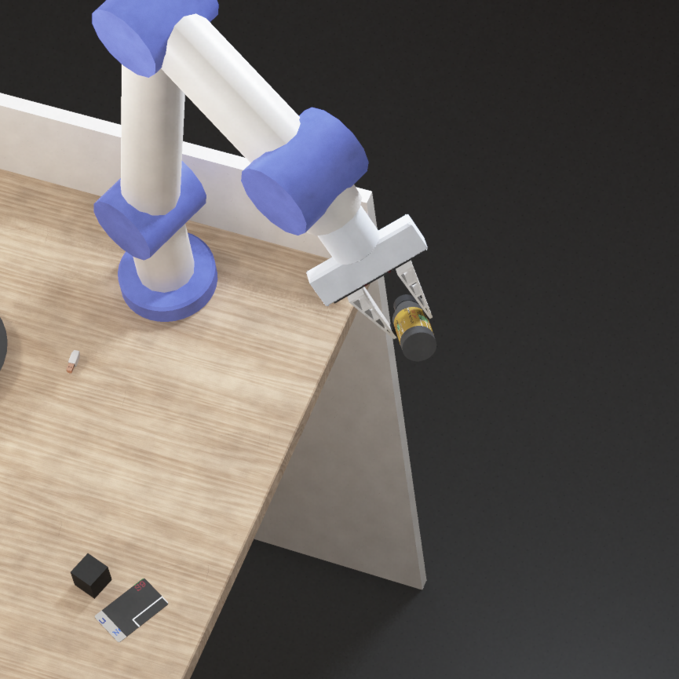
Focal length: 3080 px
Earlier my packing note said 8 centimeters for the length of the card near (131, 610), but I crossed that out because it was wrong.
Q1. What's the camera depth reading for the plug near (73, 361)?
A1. about 429 centimeters

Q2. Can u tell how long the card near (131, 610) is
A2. about 9 centimeters

